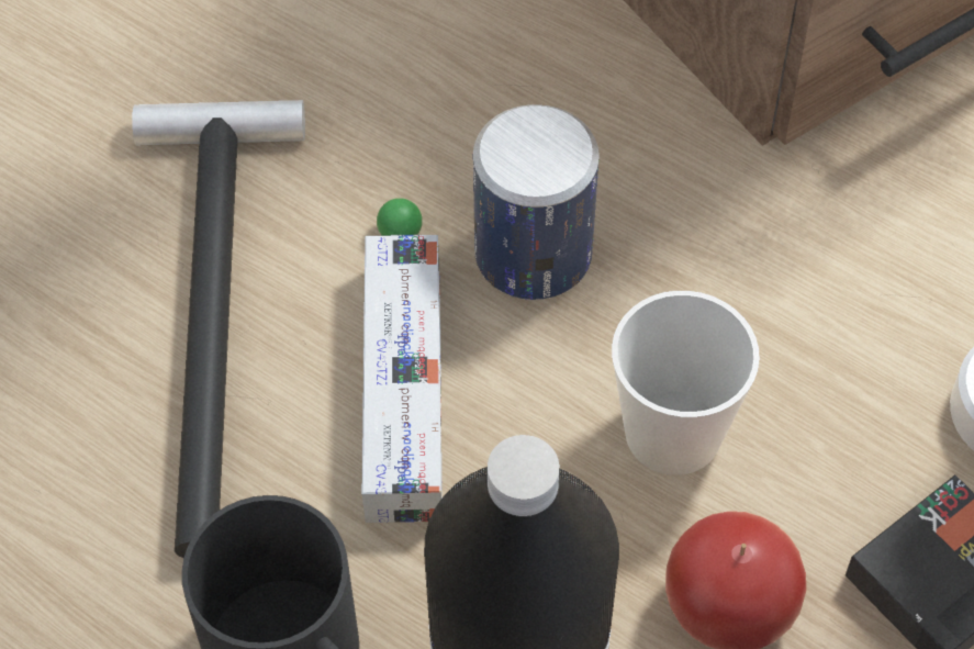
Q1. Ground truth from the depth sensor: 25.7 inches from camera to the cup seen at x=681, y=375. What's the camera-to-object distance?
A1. No need to estimate: it's 25.7 inches.

